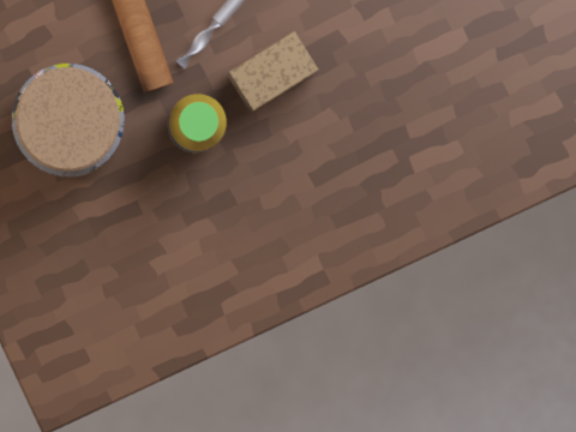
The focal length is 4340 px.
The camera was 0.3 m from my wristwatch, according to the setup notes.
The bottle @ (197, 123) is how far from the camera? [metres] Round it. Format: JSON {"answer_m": 3.4}
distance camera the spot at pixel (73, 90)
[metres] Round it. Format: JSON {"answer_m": 3.4}
